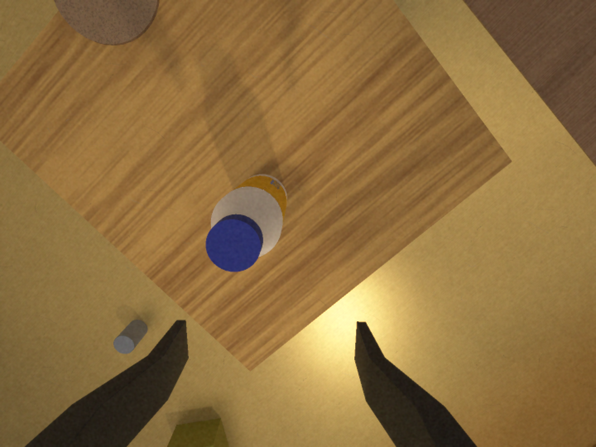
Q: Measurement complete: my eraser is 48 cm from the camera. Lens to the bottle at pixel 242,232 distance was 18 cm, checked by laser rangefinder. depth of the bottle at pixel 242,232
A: 18 cm
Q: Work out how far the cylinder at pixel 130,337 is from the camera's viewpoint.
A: 33.5 cm
